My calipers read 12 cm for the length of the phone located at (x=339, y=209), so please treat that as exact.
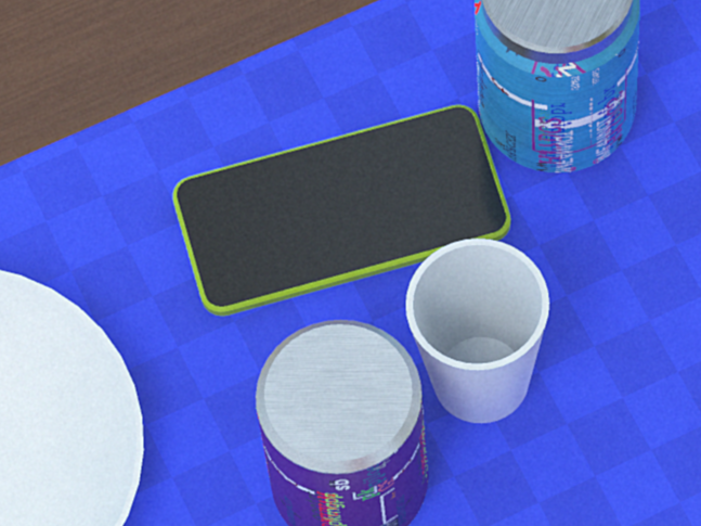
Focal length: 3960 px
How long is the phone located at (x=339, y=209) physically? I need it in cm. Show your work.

Real span = 12.0 cm (given)
Answer: 12.0 cm
